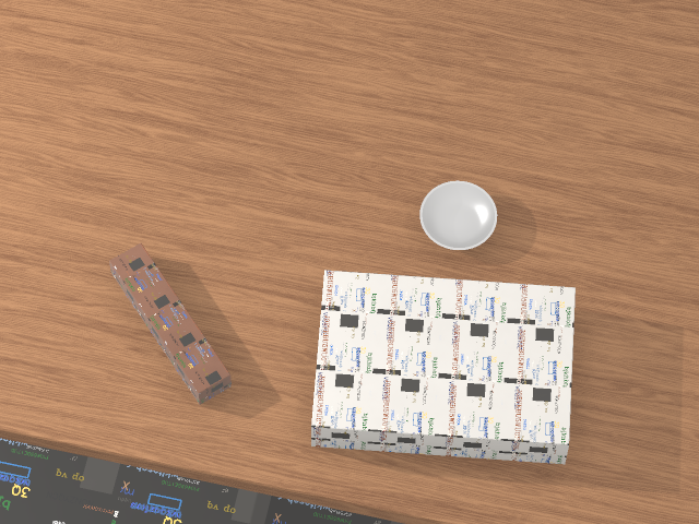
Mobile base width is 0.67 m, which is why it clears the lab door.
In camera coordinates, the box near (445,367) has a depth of 3.3 m.
